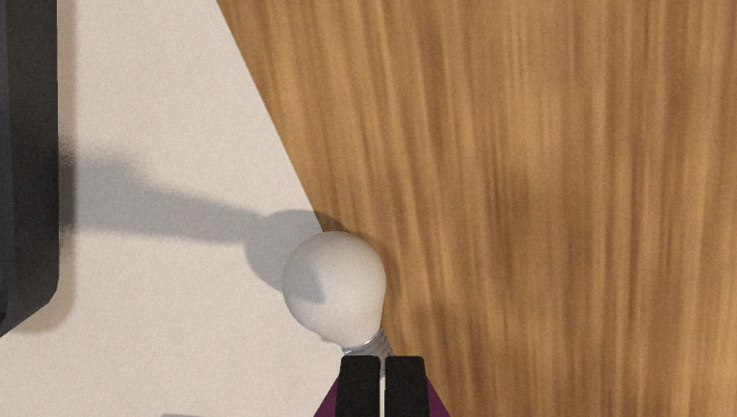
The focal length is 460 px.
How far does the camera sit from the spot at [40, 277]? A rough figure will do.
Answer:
17 cm
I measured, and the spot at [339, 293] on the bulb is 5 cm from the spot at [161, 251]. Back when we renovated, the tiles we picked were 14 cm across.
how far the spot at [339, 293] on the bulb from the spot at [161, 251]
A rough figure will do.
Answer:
5 cm
